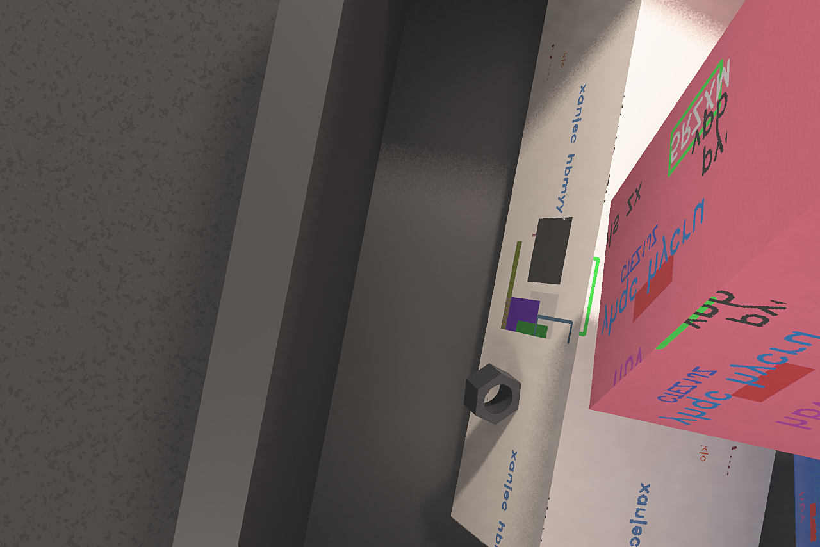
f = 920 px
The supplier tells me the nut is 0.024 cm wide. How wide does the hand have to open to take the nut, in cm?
That 0.024 cm doesn't fit this picture. I'd estimate 2 cm.

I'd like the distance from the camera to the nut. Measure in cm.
30.5 cm

